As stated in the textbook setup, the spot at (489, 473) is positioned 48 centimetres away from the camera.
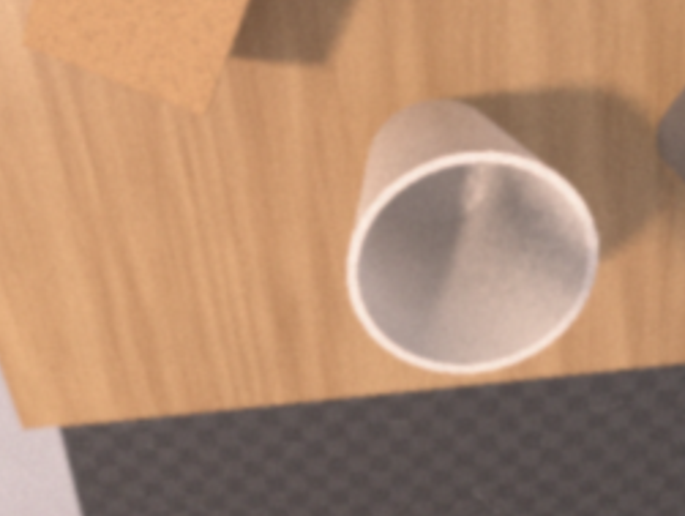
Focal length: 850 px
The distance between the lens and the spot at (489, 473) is 48 centimetres.
